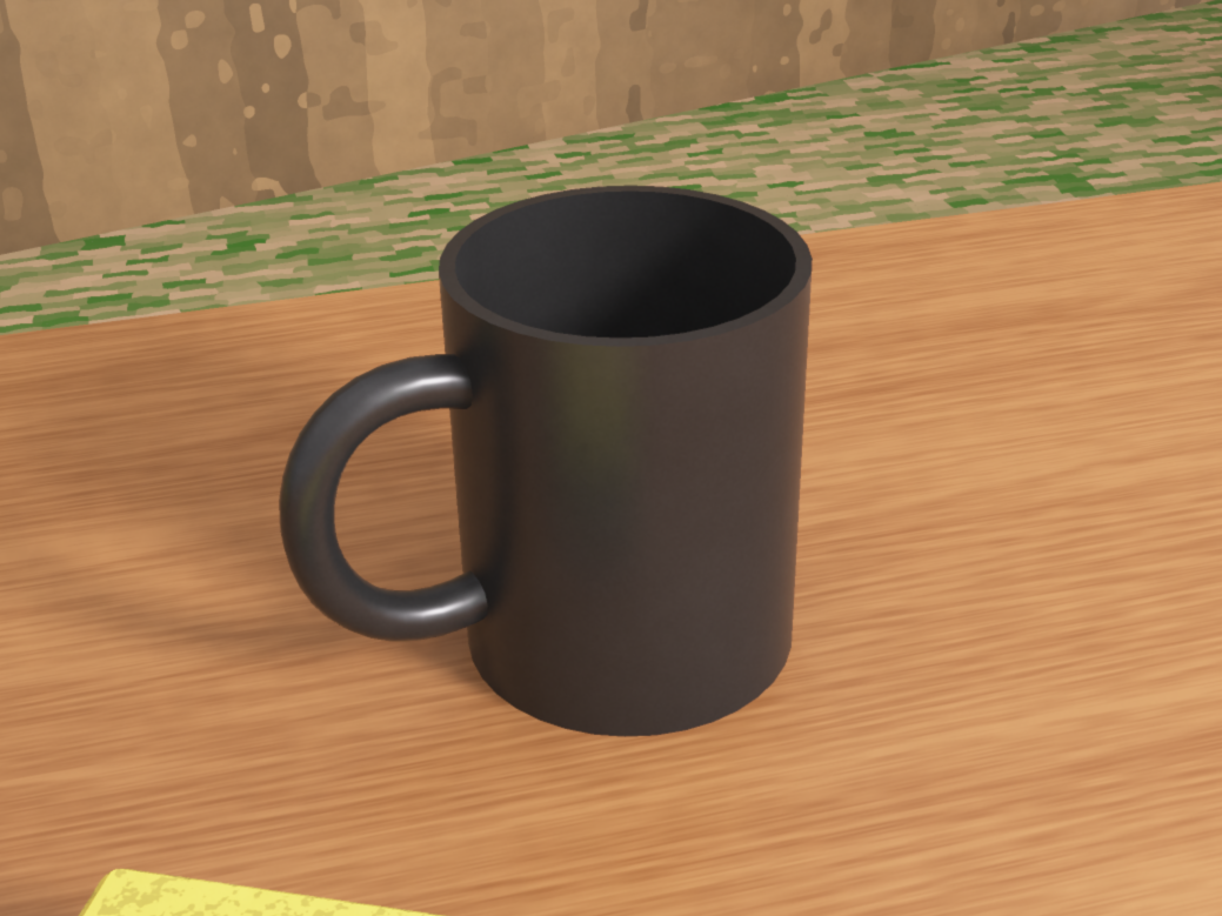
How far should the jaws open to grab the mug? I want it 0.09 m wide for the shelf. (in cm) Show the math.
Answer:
Distance from the camera ≈ 30.1 cm
Opposite edges: (295, 442), (800, 470)
Span in the image = √((800 - 295)² + (470 - 442)²) = 506 px
Focal length ≈ 1650 px
True span = distance from the camera × span in the image / focal length = 30.1 × 506 / 1650 = 9.2 cm
